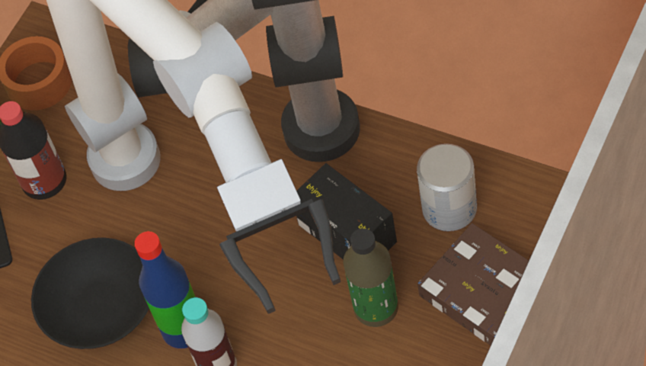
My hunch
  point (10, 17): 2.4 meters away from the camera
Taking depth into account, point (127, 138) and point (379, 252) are 0.4 meters apart.
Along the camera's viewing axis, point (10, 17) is 3.5 meters out.
